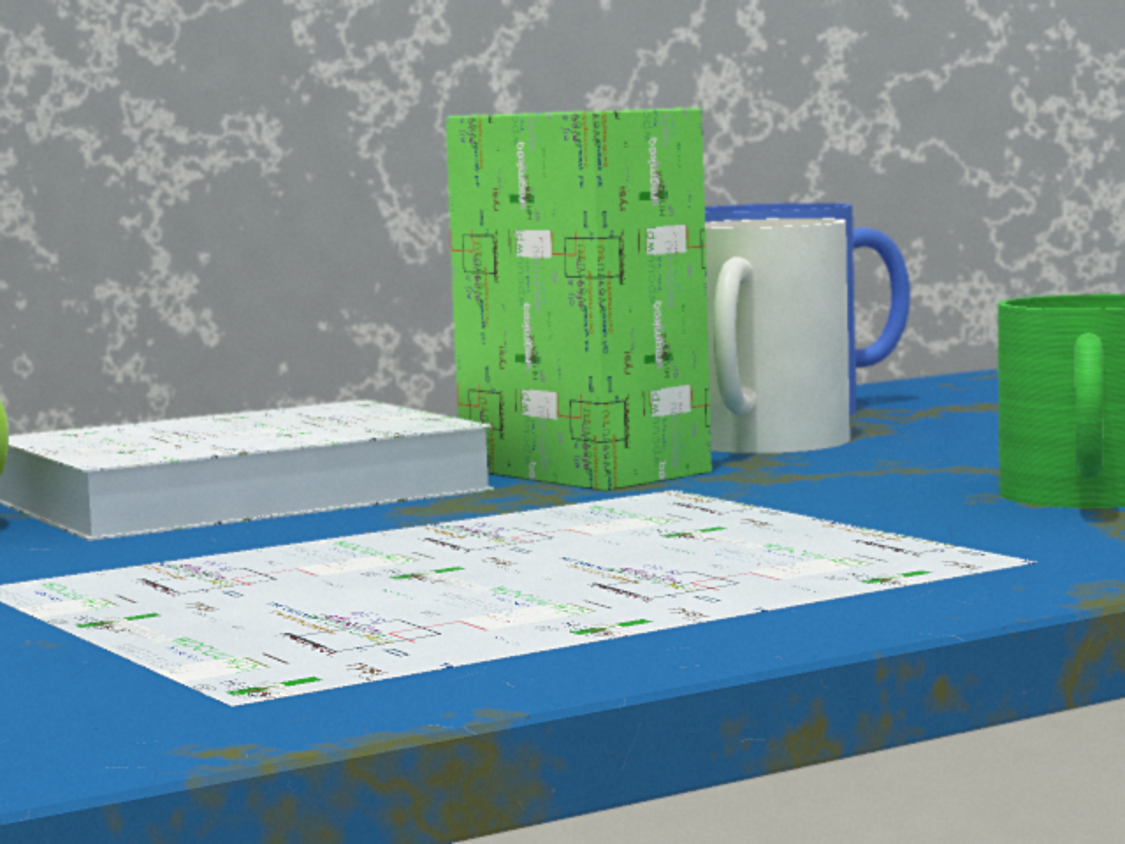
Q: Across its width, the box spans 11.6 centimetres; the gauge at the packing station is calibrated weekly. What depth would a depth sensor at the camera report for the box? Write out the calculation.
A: Physical span ≈ 11.6 cm, as given
Endpoints: (454, 305), (705, 297)
Span in pixels = √((705 − 454)² + (305 − 297)²) = 251 px
Focal length ≈ 2360 px
Depth = focal length × physical span / span in pixels = 2360 × 11.6 / 251 = 109.1 cm
